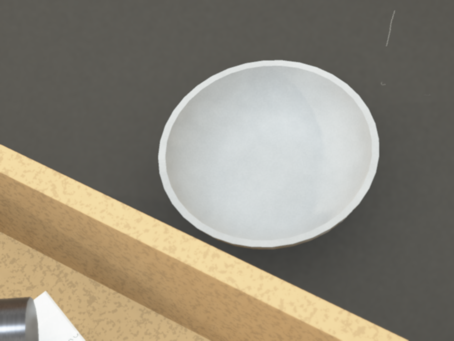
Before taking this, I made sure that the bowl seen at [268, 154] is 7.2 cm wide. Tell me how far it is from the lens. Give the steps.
True span ≈ 7.2 cm (your figure)
Edges: (158, 154), (378, 154)
Apparent span = 378 - 158 = 220 px
Focal length ≈ 1000 px
Distance from the camera = focal length * true span / apparent span = 1000 * 7.2 / 220 = 32.7 cm
